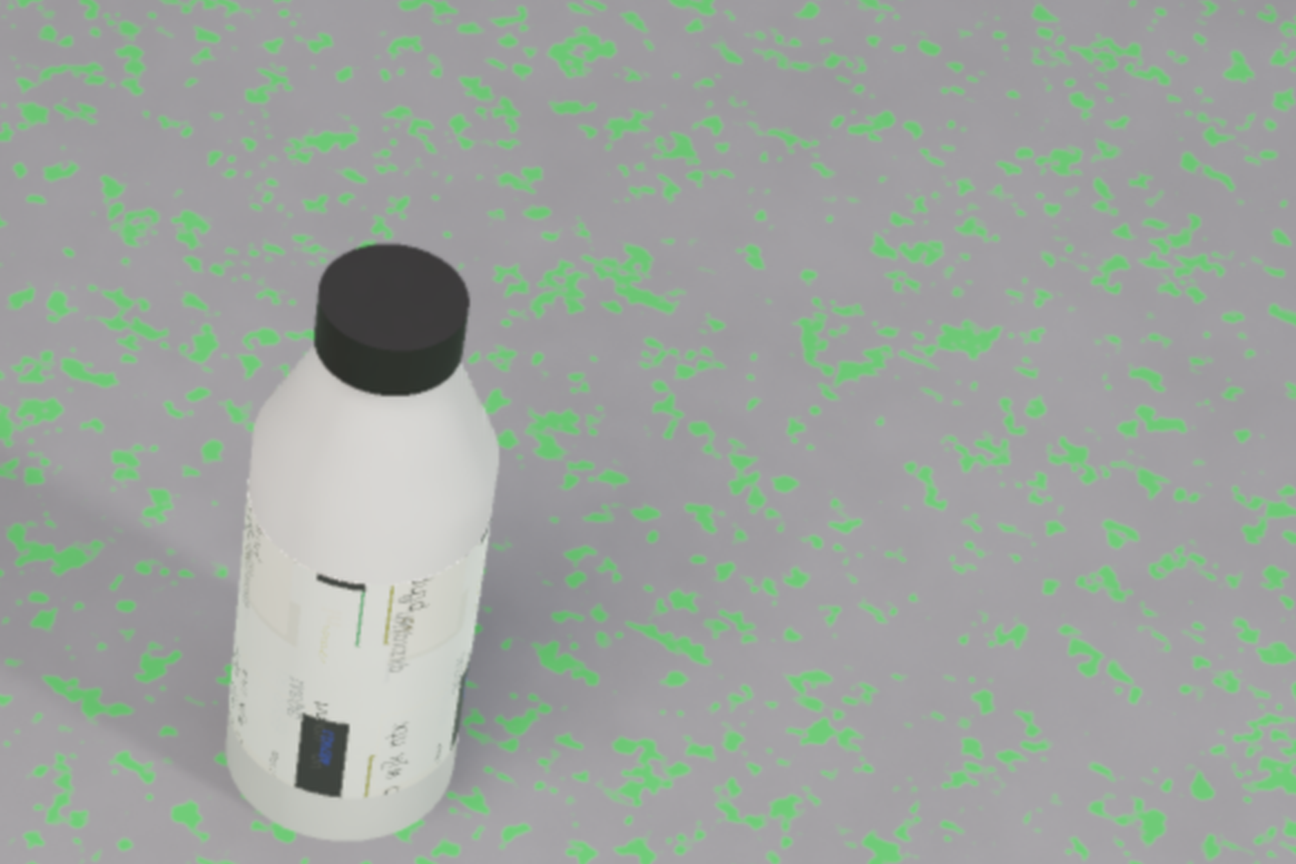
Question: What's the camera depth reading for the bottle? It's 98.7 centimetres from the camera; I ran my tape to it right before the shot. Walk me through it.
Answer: Distance ≈ 98.7 cm (given)
There's nothing to calculate: the depth is 98.7 cm.
